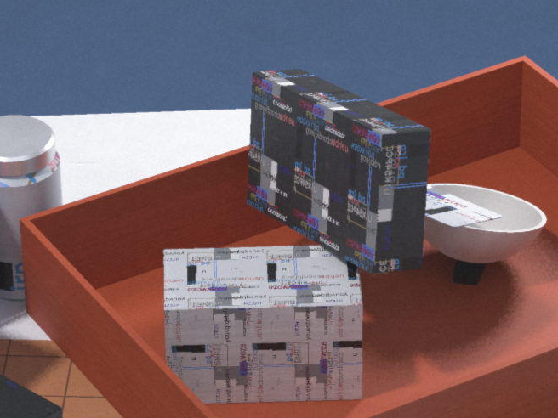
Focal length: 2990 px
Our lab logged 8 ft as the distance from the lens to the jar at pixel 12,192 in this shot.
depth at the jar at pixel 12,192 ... 8 ft
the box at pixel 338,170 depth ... 8 ft
